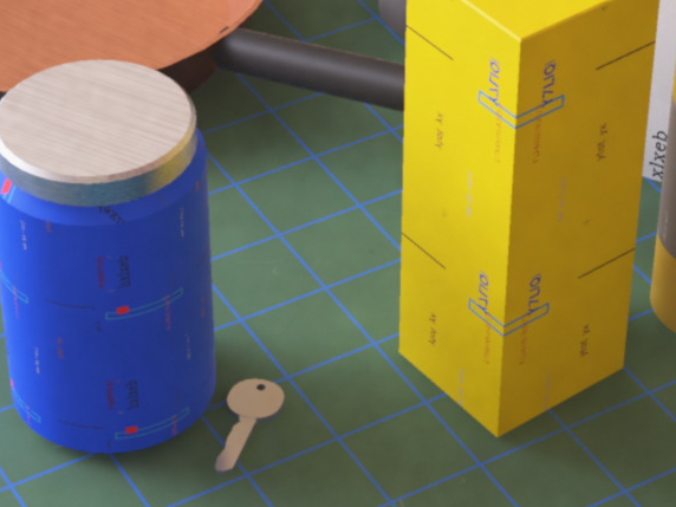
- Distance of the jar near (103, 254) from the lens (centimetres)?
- 94.7 centimetres
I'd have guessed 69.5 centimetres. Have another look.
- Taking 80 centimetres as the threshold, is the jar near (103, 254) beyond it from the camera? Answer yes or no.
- yes
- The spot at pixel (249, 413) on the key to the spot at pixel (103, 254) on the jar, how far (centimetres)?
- 12.5 centimetres
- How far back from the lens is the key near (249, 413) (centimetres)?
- 103.7 centimetres
